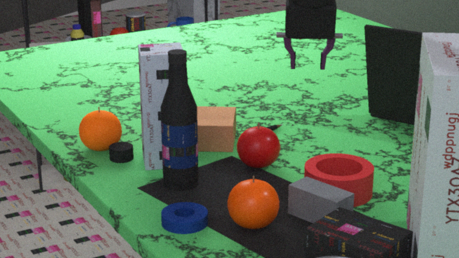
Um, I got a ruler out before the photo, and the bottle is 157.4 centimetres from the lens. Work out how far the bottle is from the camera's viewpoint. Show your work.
Distance from the camera = 157.4 cm (from the question)
There's nothing to calculate: the depth is 157.4 cm.
